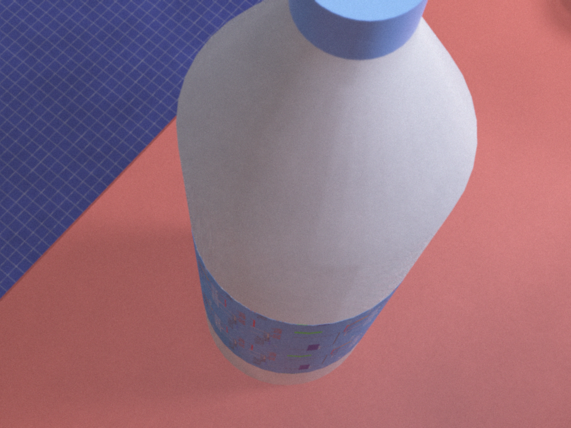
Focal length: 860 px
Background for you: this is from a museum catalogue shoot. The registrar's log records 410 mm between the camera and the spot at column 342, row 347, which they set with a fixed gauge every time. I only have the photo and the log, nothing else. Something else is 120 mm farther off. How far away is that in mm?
530
